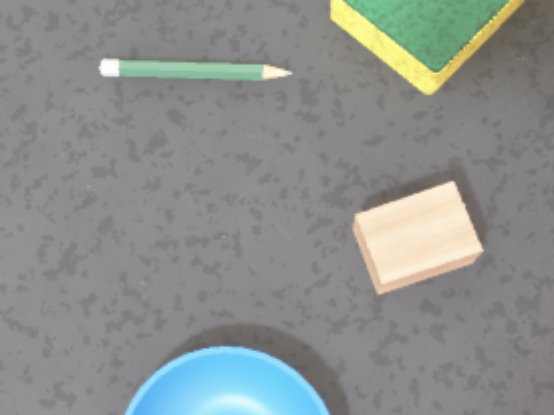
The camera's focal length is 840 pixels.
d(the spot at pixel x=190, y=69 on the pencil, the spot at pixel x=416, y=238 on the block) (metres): 0.152
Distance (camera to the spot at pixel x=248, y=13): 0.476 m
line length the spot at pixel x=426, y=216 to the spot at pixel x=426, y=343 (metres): 0.063
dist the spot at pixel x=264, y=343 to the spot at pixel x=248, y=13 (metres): 0.183
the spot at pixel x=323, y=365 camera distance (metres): 0.421
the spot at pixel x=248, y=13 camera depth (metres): 0.476
